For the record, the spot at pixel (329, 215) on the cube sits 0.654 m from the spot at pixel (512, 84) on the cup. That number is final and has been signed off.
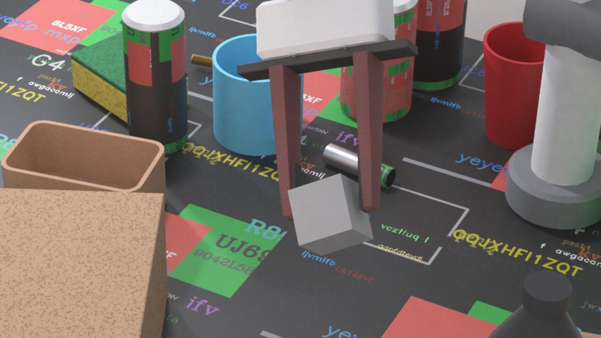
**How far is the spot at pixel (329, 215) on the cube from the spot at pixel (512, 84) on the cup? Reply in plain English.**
It's 0.654 m, as stated.

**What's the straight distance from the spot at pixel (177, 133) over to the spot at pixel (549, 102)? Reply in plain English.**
0.455 m

